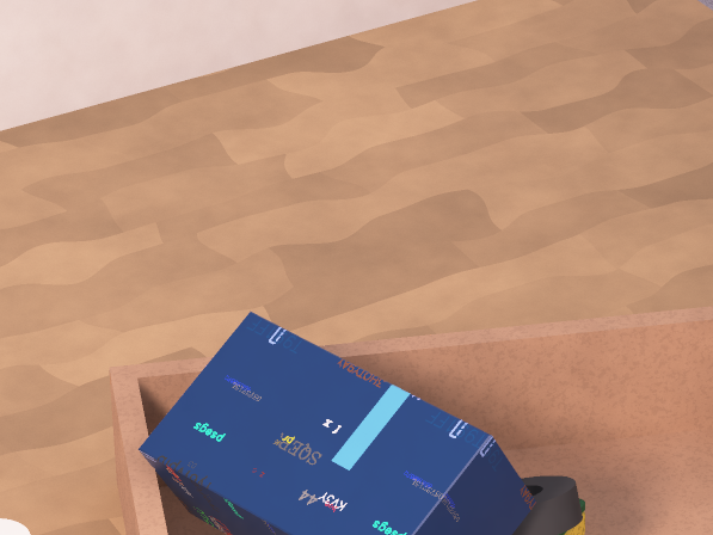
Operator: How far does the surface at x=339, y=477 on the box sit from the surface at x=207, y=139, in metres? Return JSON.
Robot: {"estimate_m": 0.58}
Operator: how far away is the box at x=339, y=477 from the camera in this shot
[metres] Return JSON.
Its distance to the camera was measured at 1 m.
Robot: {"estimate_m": 1}
